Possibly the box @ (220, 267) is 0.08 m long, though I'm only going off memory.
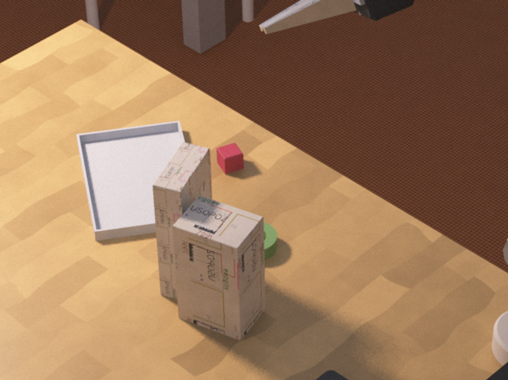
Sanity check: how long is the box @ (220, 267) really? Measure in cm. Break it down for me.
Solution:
Distance from the camera ≈ 212.6 cm
Edge pixels: (217, 202), (220, 333)
Apparent size = √((220 − 217)² + (333 − 202)²) = 131 px
Focal length ≈ 1730 px
Physical size = distance from the camera × apparent size ÷ focal length = 212.6 × 131 ÷ 1730 = 16.1 cm
